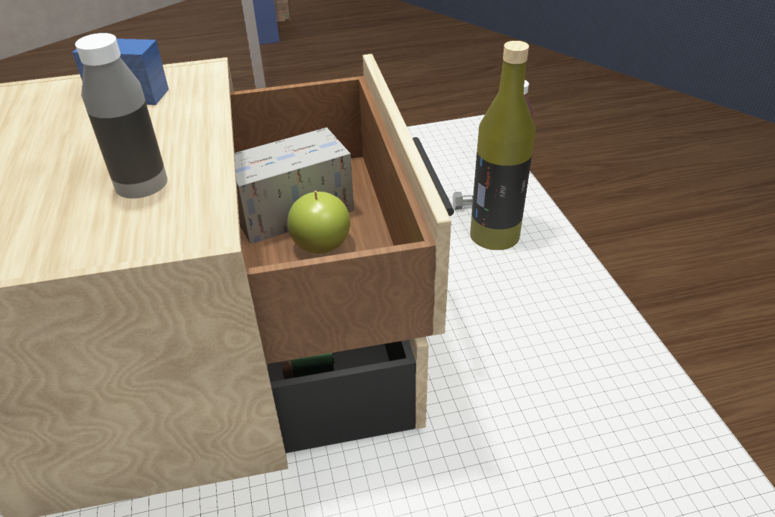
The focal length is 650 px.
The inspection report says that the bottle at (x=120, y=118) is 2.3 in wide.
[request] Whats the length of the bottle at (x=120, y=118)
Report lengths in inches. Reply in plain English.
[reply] 6.8 in end to end.
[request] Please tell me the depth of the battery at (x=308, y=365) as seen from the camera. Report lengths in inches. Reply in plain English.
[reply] That's 38.7 in.
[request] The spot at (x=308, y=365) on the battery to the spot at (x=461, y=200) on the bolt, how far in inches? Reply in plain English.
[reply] I get 20.3 in.
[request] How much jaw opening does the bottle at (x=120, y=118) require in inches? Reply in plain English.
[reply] 2.3 in wide.
